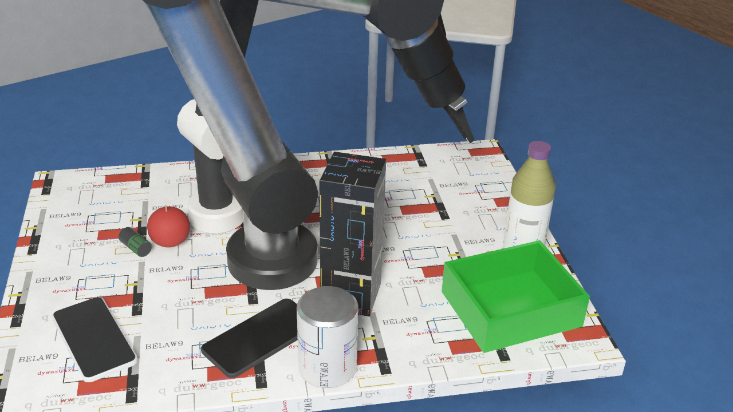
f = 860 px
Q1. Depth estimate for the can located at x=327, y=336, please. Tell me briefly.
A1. 1017 millimeters, roughly.

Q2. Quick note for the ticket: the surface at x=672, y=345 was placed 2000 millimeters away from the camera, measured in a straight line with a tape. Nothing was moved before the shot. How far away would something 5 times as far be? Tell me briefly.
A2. That would be 10000 millimeters.

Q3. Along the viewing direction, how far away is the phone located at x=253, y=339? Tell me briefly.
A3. 1059 millimeters.

